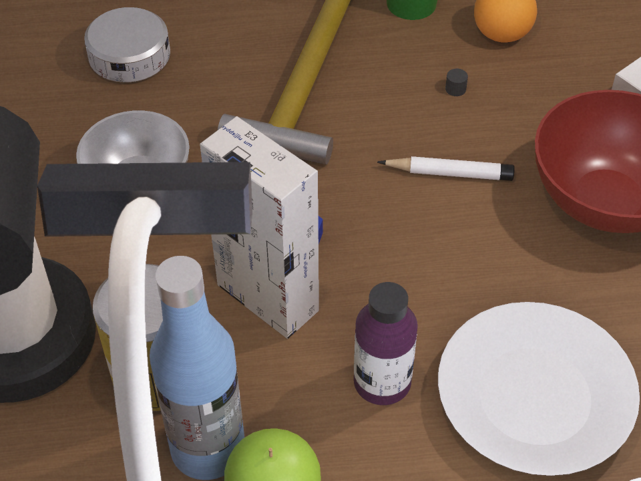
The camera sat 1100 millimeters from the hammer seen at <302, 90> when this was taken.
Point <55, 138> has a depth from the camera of 1092 millimeters.
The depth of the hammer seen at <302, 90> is 1100 millimeters.
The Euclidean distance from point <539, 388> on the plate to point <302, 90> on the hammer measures 376 millimeters.
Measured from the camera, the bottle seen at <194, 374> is 759 millimeters away.
